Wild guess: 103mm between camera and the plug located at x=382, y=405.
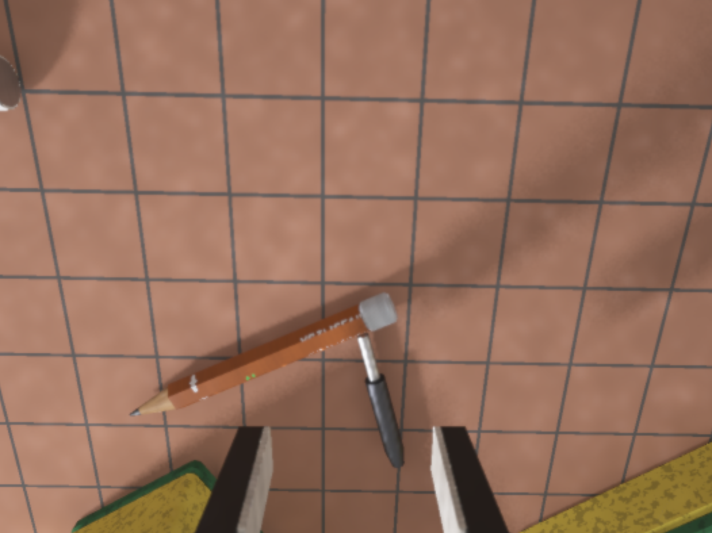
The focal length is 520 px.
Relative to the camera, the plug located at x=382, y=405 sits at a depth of 179mm.
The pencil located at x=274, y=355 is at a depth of 170mm.
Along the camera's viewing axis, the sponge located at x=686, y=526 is 172mm out.
